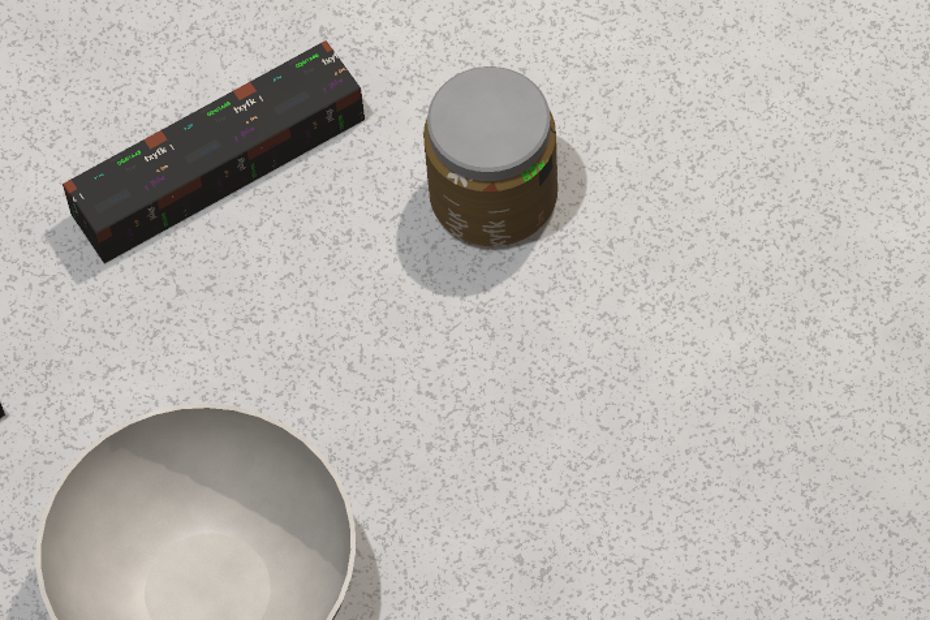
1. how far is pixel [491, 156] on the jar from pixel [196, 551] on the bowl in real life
0.3 metres
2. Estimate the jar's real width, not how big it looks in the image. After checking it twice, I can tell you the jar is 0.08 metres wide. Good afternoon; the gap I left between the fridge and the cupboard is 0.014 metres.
0.08 metres
